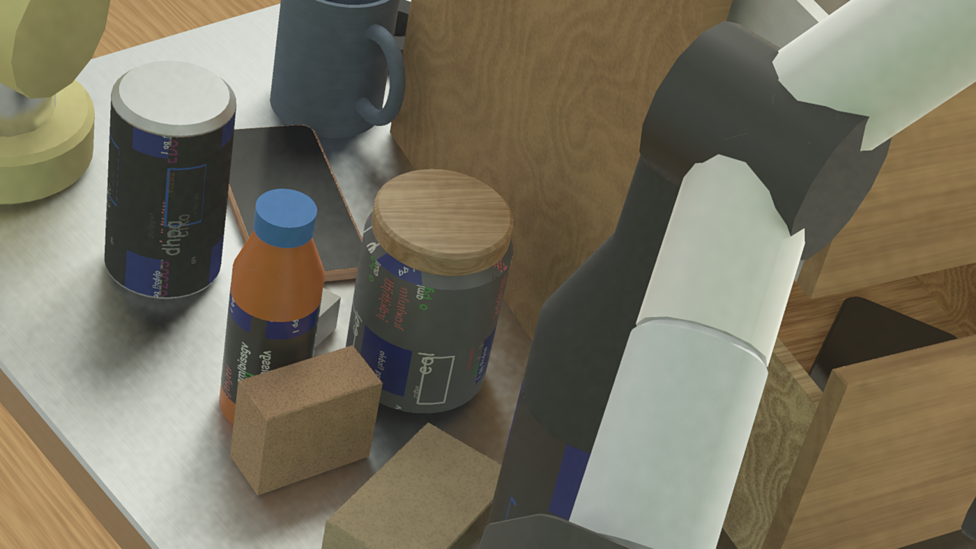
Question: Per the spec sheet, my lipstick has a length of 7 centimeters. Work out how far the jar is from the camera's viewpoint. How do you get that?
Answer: Actual span ≈ 13.1 cm
Edge pixels: (410, 412), (450, 171)
Span in the image = √((450 − 410)² + (412 − 171)²) = 244 px
Focal length ≈ 1840 px
Depth = focal length × actual span ÷ span in the image = 1840 × 13.1 ÷ 244 = 98.8 cm
